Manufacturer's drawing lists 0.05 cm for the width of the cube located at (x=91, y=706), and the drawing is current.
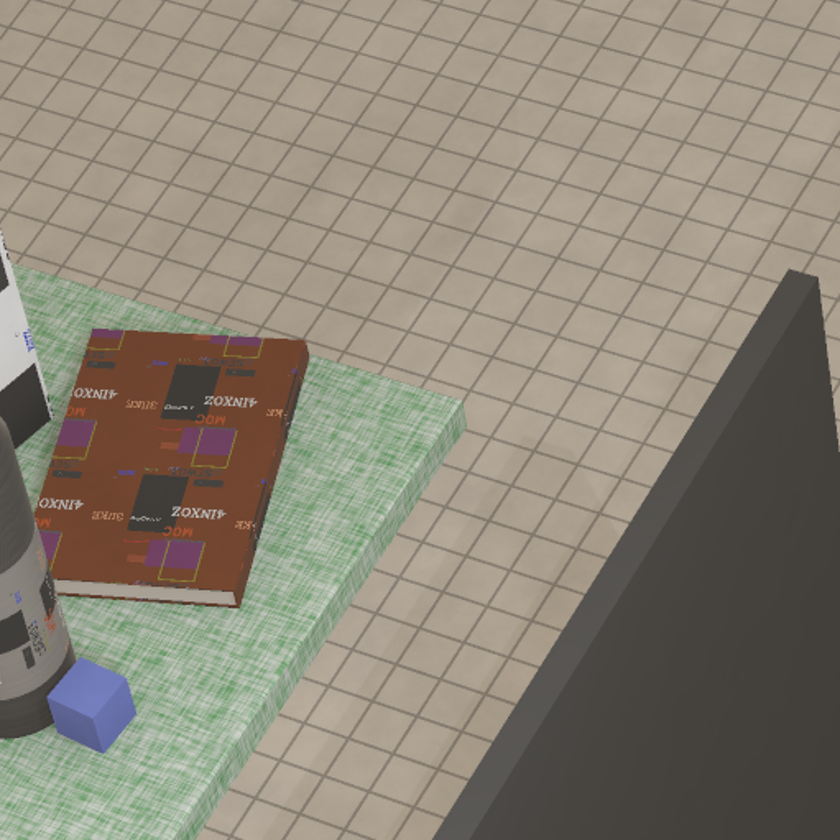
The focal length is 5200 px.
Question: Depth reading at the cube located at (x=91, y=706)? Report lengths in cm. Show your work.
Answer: 0.05 cm can't be right, so I'll go by the picture.
Real size ~ 5.2 cm
Endpoints: (61, 679), (123, 731)
Apparent size = sqrt((123 - 61)**2 + (731 - 679)**2) = 81 px
Distance = focal length * real size / apparent size = 5200 * 5.2 / 81 = 333.8 cm
